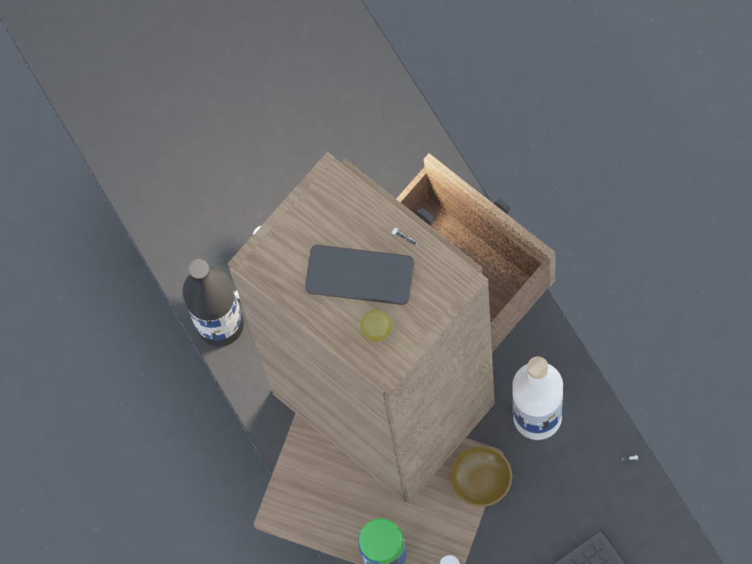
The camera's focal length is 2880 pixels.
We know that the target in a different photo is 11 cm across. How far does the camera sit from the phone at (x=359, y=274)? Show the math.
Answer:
Actual span ≈ 6.7 cm
Edges: (356, 298), (362, 250)
Apparent span = √((362 − 356)² + (298 − 250)²) = 48 px
Distance = focal length × actual span / apparent span = 2880 × 6.7 / 48 = 402.0 cm
